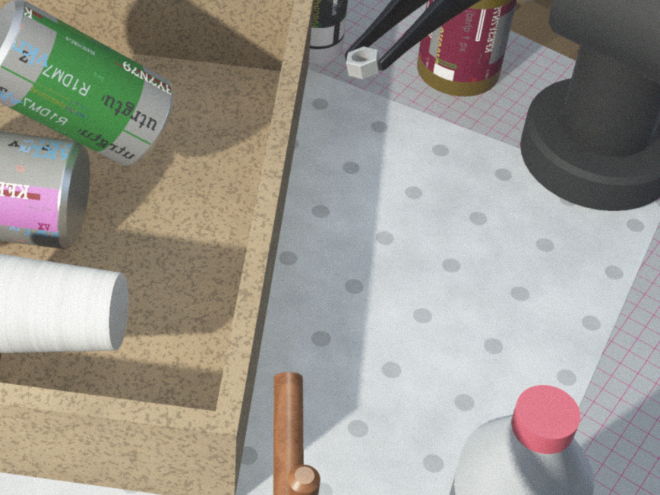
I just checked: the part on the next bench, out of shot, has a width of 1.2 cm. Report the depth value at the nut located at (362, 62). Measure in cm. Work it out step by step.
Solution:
True size: about 1.3 cm
Endpoints: (346, 63), (377, 63)
Apparent size = 377 - 346 = 31 px
Focal length: about 1270 px
Depth = focal length * true size / apparent size = 1270 * 1.3 / 31 = 53.3 cm
